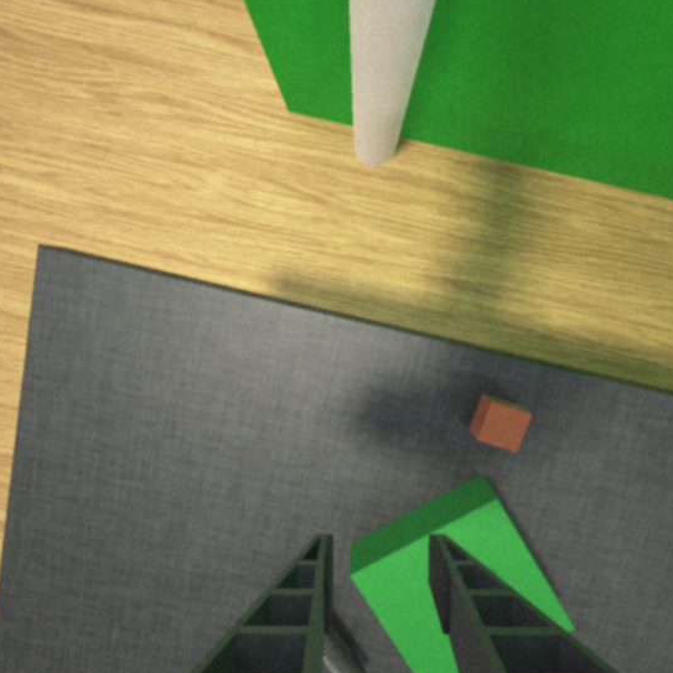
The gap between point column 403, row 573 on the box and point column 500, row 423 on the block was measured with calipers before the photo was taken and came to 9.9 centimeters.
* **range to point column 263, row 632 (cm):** 7.1
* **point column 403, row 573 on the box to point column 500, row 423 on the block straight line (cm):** 9.9
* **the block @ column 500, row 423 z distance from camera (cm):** 21.8
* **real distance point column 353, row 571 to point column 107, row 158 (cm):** 84.5
